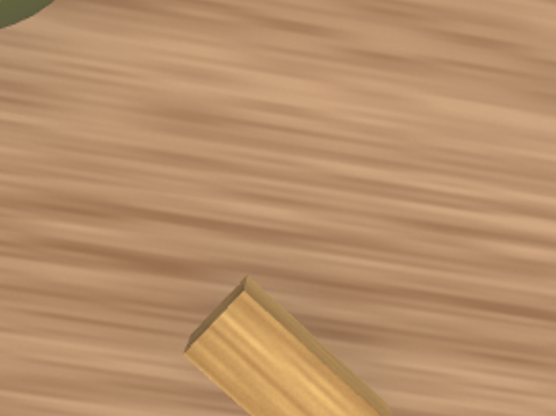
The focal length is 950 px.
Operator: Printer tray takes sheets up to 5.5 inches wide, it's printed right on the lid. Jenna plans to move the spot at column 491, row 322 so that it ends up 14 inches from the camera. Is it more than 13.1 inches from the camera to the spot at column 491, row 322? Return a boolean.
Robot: False
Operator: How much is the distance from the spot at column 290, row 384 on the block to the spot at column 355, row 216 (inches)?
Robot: 1.9 inches
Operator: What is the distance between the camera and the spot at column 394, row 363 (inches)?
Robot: 10.2 inches
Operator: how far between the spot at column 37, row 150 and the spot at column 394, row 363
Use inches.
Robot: 4.4 inches
